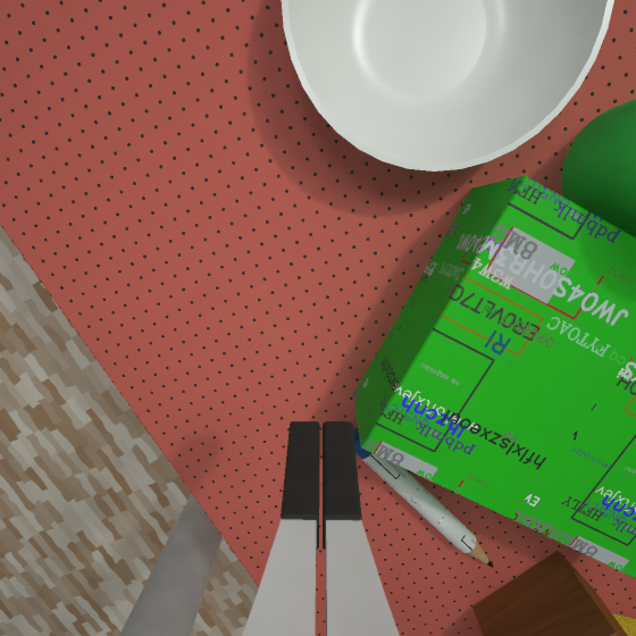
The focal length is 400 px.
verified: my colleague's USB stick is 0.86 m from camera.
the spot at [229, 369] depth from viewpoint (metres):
0.261
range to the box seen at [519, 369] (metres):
0.188
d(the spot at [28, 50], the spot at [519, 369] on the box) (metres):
0.309
